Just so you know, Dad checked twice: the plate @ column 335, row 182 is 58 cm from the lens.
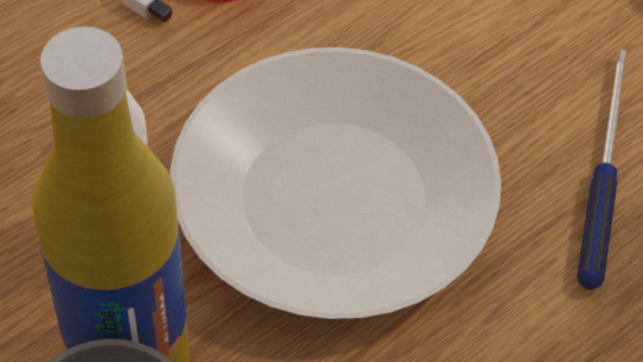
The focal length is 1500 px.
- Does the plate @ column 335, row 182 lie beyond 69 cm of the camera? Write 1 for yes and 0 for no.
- 0
